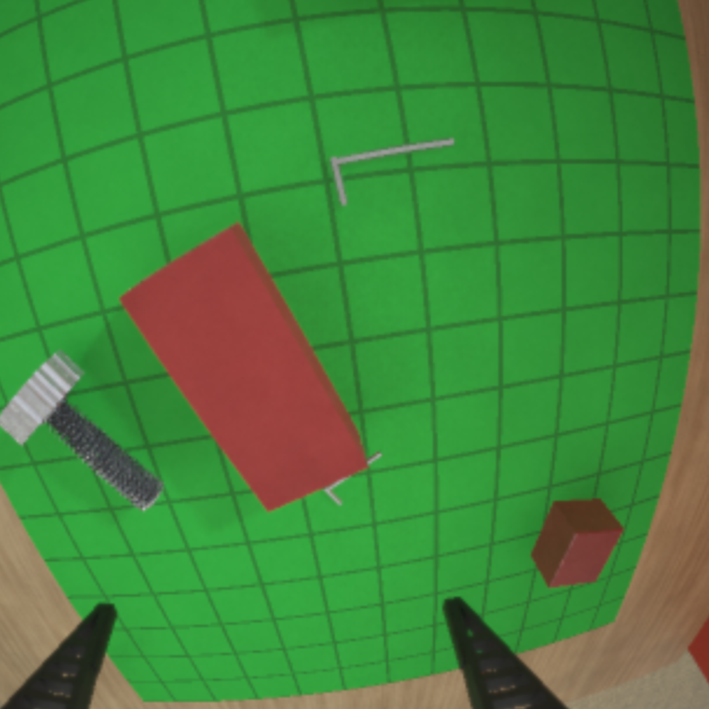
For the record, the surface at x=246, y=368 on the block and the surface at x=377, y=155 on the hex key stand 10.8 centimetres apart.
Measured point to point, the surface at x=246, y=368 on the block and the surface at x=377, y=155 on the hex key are 10.8 centimetres apart.
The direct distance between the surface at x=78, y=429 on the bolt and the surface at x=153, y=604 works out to 16.1 centimetres.
